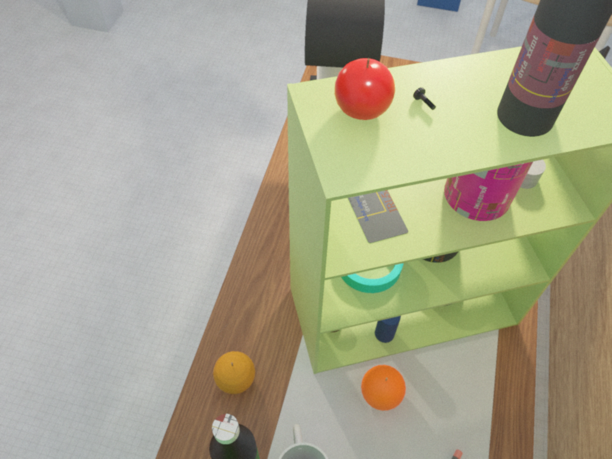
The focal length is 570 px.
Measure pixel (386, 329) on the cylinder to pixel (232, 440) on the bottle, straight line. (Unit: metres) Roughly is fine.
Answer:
0.34m
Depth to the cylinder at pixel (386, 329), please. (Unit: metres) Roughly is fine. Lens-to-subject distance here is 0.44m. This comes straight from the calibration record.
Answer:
0.44m
